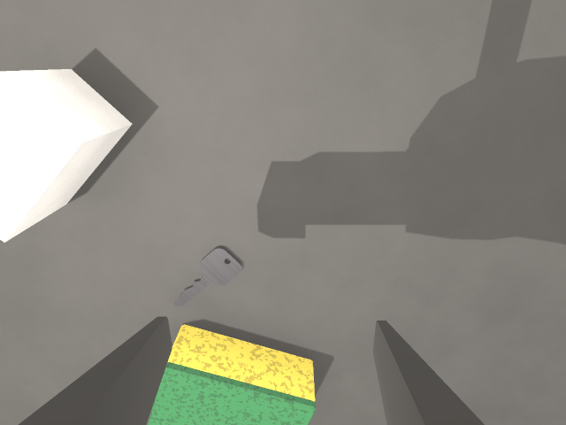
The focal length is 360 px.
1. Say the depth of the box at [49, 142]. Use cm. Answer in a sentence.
The depth is 15 cm.
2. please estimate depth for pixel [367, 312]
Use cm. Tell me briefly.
Approximately 23.9 cm.
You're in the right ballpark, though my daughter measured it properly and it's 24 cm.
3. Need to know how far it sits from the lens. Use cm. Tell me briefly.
Depth: 24 cm.
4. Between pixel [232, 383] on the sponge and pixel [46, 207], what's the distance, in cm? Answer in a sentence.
I get 14.2 cm.
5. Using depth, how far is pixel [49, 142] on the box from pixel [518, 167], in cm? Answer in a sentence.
It comes to 23.3 cm.
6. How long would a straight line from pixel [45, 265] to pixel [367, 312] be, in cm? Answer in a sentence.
It comes to 21.3 cm.
